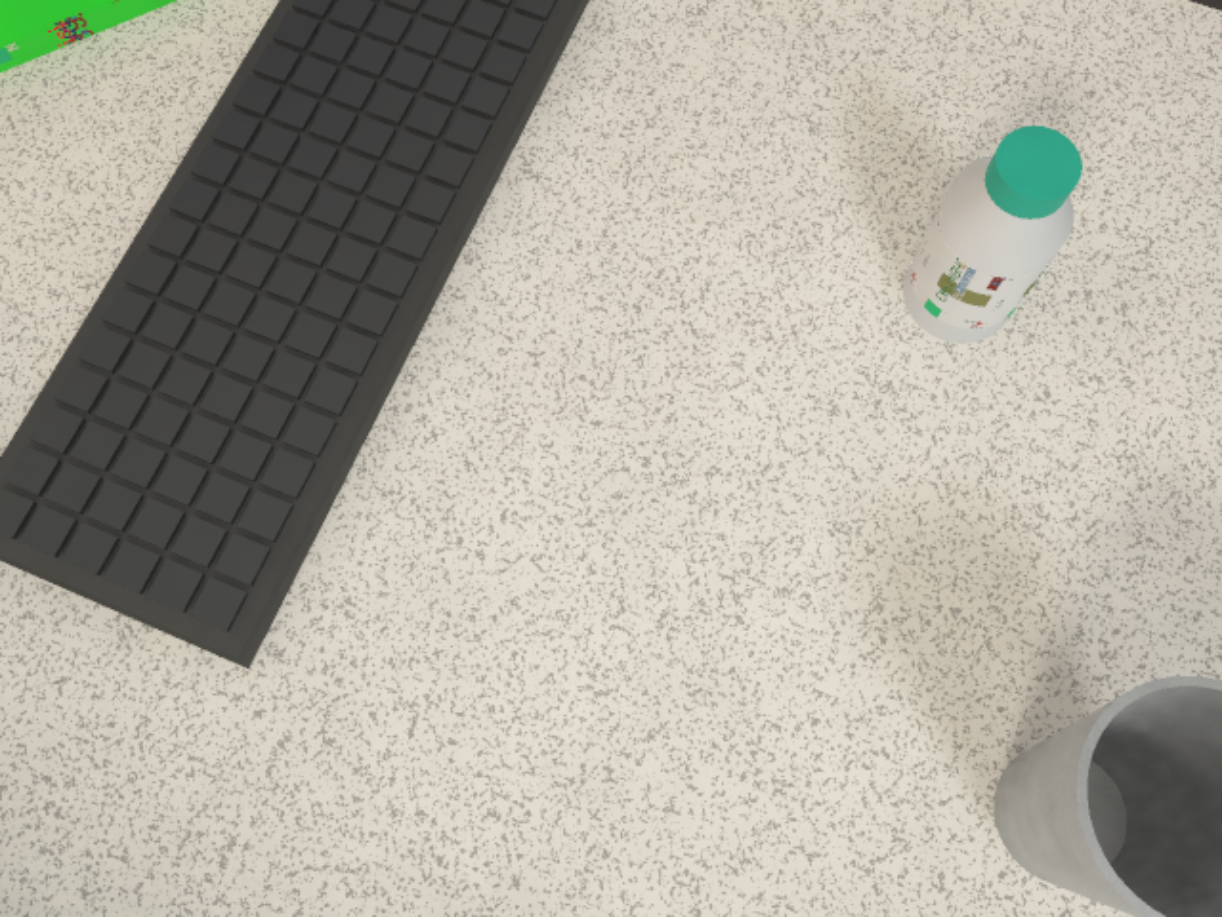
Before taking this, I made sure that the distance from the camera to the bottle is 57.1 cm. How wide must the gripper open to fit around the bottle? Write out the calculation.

Depth ~ 57.1 cm (given)
Opposite edges: (943, 199), (1045, 267)
Size in the image = sqrt((1045 - 943)**2 + (267 - 199)**2) = 123 px
Focal length ~ 1150 px
Actual size = depth * size in the image / focal length = 57.1 * 123 / 1150 = 6.1 cm
